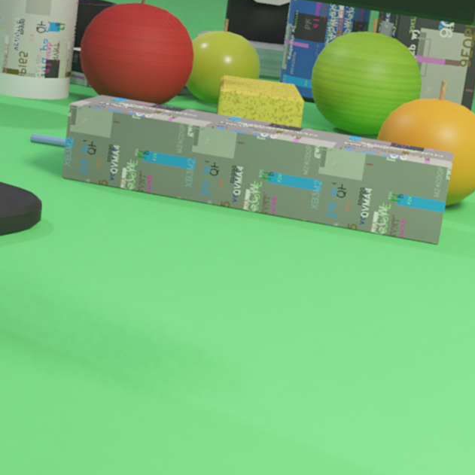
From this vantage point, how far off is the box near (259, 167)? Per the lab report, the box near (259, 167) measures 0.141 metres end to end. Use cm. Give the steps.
Physical span = 14.1 cm (as stated)
Edges: (66, 135), (445, 198)
Span in the image = √((445 - 66)² + (198 - 135)²) = 384 px
Focal length ≈ 1050 px
Distance = focal length · physical span / span in the image = 1050 · 14.1 / 384 = 38.6 cm
